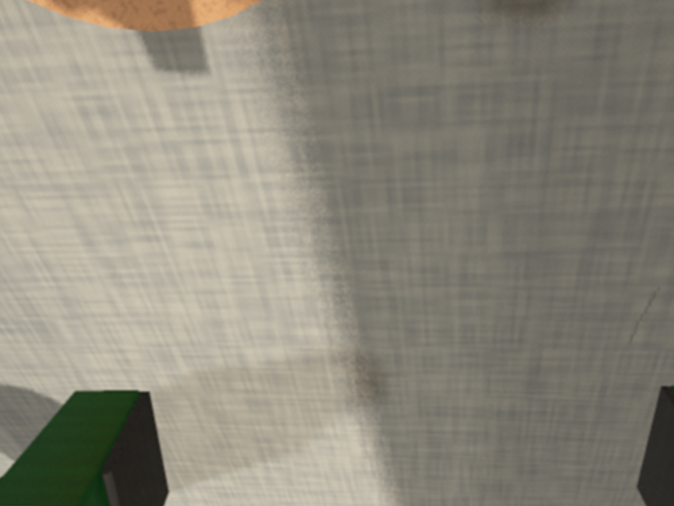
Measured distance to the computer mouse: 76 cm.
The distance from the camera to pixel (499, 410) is 20 cm.
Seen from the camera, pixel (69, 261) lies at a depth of 18 cm.
